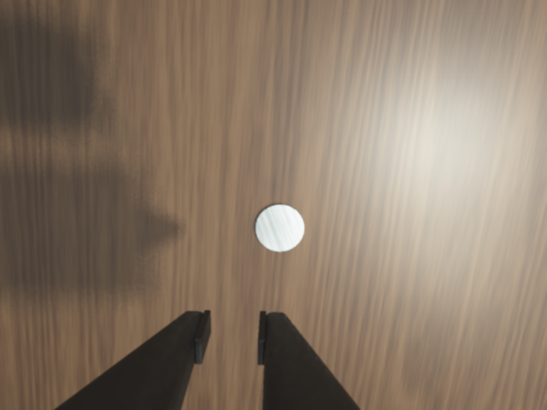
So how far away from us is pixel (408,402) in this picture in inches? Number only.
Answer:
8.6
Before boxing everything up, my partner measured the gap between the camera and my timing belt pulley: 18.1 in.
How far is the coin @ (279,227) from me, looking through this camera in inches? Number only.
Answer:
7.7
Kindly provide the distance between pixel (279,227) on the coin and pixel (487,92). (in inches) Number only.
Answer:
4.6
